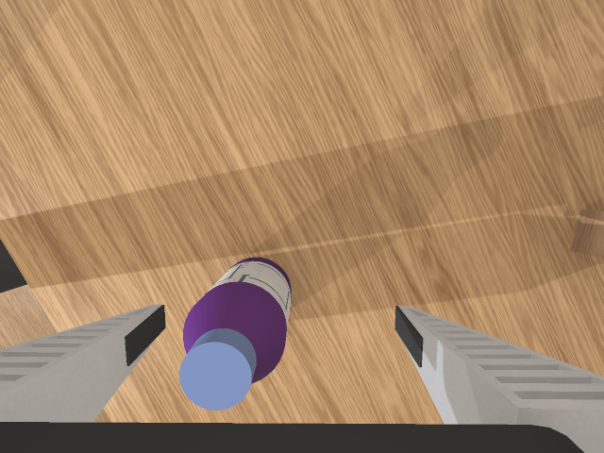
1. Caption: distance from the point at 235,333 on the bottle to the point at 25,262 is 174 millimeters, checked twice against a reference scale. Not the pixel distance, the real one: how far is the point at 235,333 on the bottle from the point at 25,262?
Straight line: 174 millimeters.
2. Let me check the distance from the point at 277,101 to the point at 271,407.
I get 197 millimeters.
